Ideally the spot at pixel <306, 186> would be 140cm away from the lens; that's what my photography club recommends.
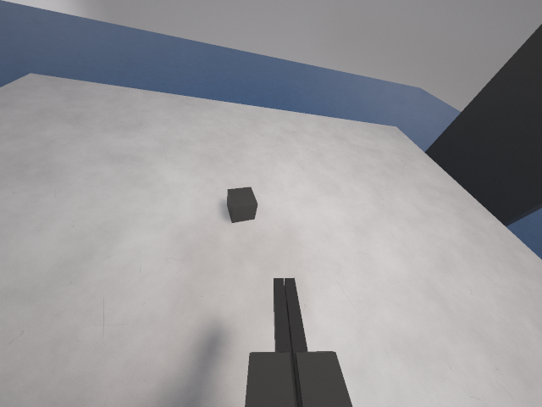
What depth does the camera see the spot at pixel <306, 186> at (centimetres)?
36cm
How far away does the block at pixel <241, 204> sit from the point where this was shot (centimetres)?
26cm
